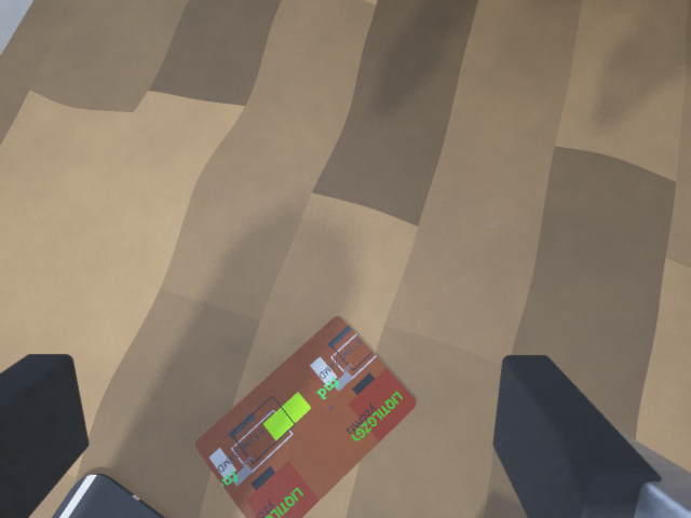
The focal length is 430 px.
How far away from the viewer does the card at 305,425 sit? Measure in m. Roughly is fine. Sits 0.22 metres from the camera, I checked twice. The stated value is 0.22 metres.
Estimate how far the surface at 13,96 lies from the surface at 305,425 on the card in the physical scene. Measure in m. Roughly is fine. Straight line: 0.29 metres.
